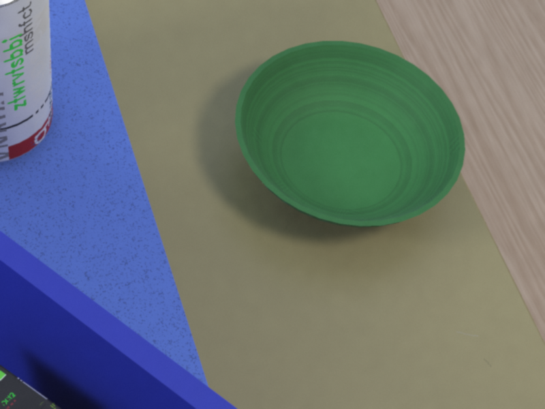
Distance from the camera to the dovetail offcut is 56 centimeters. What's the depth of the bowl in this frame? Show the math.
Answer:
Real size ≈ 12.3 cm
Edge pixels: (241, 91), (458, 177)
Apparent size = √((458 - 241)² + (177 - 91)²) = 233 px
Focal length ≈ 1120 px
Depth = focal length · real size / apparent size = 1120 · 12.3 / 233 = 59.1 cm
